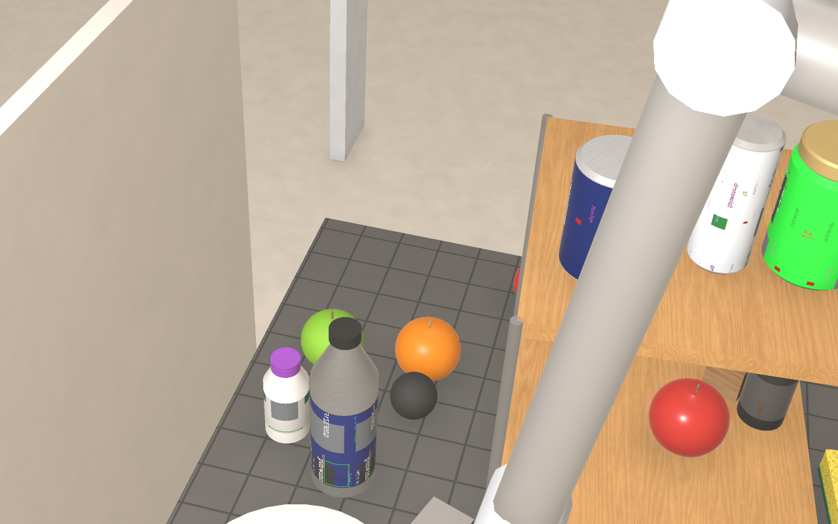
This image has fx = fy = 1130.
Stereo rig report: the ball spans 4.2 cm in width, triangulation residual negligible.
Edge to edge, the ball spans 4.2 cm.
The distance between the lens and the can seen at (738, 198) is 78.6 cm.
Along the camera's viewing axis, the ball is 101.4 cm out.
